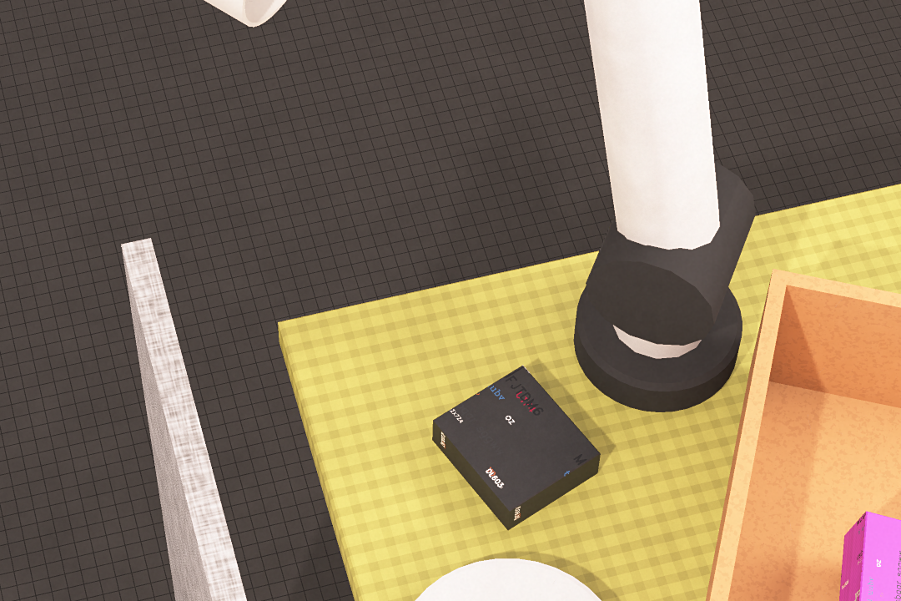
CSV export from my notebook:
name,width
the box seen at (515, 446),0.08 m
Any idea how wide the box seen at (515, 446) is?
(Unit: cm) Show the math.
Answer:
Actual span ≈ 8.0 cm (as stated)
No estimate is needed, so the answer is 8.0 cm.
